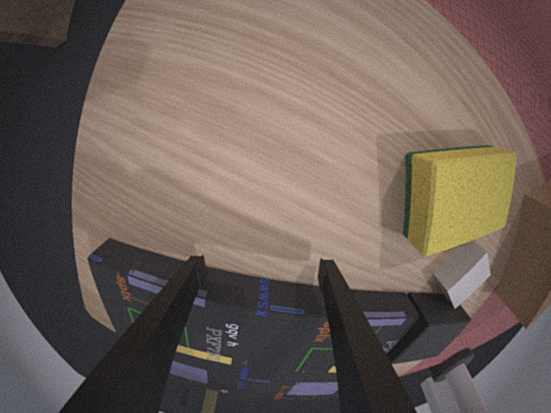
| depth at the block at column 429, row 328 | 4.5 in |
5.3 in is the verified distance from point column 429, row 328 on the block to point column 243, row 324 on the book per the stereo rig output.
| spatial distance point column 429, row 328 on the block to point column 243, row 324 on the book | 5.3 in |
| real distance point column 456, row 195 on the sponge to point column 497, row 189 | 1.7 in |
